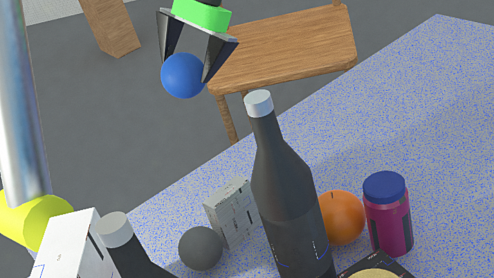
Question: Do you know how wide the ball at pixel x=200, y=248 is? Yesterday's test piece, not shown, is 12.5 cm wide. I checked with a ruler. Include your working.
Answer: Depth: about 87.0 cm
Edges: (184, 264), (216, 232)
Size in the image = sqrt((216 - 184)^2 + (264 - 232)^2) = 45 px
Focal length: about 590 px
Physical size = depth * size in the image / focal length = 87.0 * 45 / 590 = 6.6 cm
